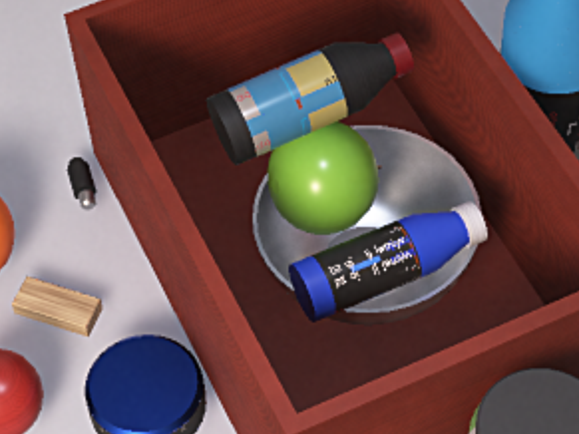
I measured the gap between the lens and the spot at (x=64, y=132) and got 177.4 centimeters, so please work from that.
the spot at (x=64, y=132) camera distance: 177.4 centimeters
